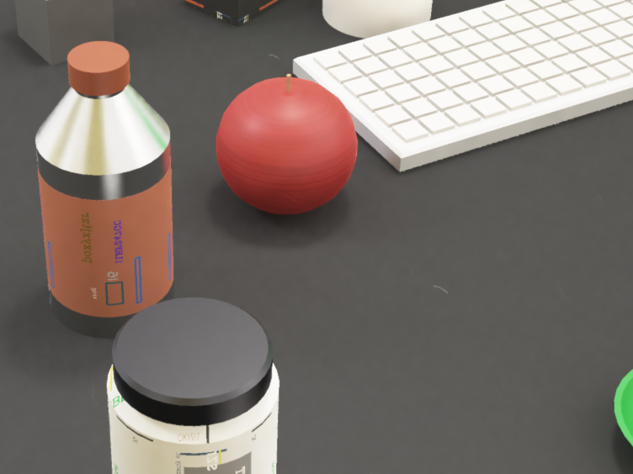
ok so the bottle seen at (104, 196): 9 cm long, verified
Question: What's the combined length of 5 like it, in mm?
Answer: 450 millimeters

